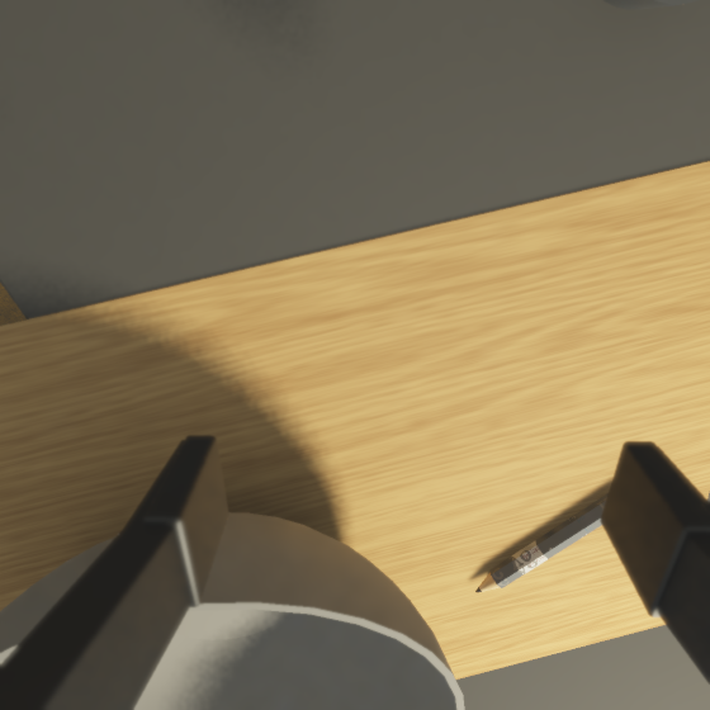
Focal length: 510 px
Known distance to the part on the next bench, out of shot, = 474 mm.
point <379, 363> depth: 207 mm.
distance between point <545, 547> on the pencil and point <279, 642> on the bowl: 152 mm.
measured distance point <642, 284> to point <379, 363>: 110 mm.
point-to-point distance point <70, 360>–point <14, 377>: 21 mm.
